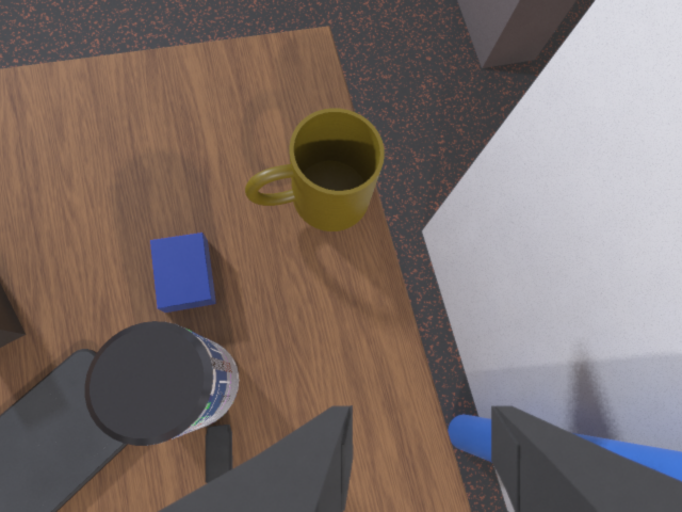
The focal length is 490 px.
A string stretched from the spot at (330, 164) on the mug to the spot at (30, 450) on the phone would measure 31 cm.
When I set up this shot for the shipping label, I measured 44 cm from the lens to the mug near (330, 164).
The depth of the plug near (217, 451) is 37 cm.
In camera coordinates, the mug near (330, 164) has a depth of 44 cm.
